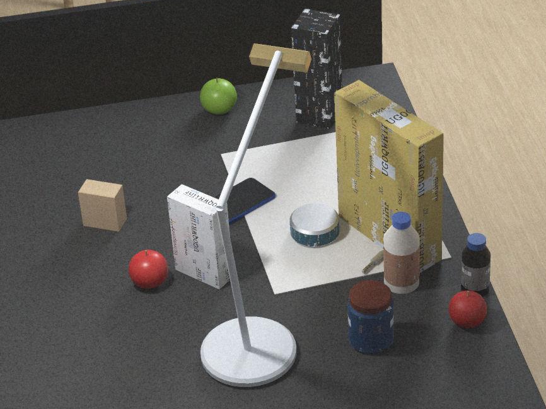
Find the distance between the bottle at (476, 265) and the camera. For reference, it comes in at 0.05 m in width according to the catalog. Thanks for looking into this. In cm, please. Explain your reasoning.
True size = 5.0 cm (as stated)
Edges: (461, 264), (490, 265)
Apparent size = √((490 − 461)² + (265 − 264)²) = 29 px
Focal length ≈ 1640 px
Depth = focal length × true size ÷ apparent size = 1640 × 5.0 ÷ 29 = 282.8 cm
